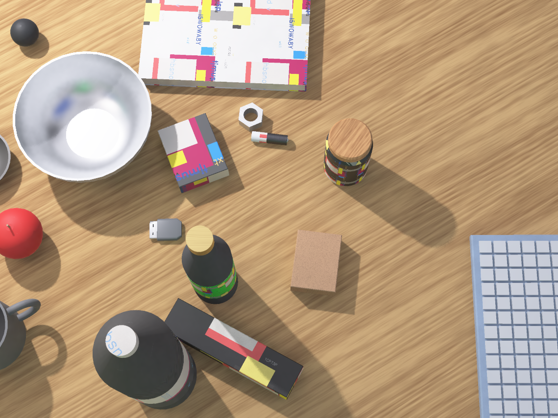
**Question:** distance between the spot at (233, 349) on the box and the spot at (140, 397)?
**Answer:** roughly 0.19 m

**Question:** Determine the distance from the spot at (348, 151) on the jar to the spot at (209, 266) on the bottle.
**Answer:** roughly 0.24 m

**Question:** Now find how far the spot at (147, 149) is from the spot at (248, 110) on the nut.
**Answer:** roughly 0.151 m

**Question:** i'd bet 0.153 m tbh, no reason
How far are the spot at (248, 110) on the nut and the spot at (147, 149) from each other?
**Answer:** roughly 0.151 m

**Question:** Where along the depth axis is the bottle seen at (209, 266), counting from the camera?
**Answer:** roughly 1.054 m

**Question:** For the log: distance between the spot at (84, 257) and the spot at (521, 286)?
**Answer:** roughly 0.583 m

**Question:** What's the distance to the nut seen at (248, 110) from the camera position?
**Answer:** roughly 1.282 m

